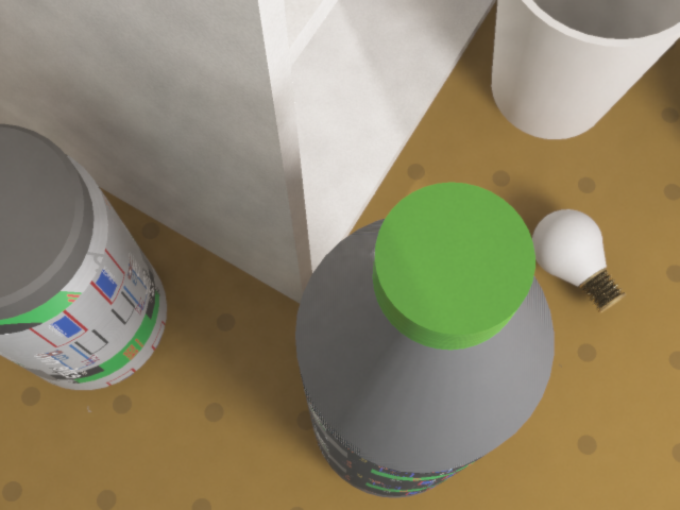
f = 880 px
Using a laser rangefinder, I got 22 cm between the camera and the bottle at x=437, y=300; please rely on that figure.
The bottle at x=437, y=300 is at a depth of 22 cm.
